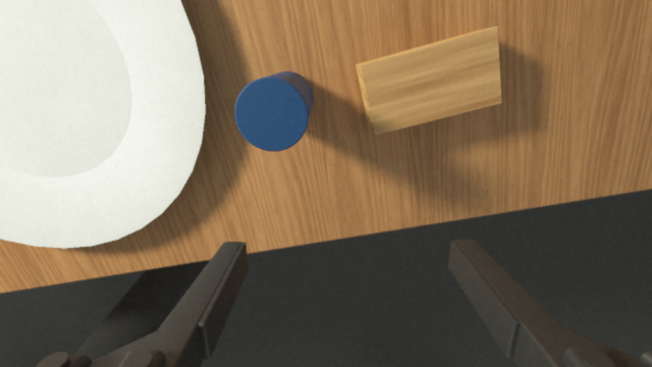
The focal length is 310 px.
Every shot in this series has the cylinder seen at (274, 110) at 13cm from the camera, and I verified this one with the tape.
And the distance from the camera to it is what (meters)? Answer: 0.13 meters
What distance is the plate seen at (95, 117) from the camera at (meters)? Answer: Roughly 0.196 meters
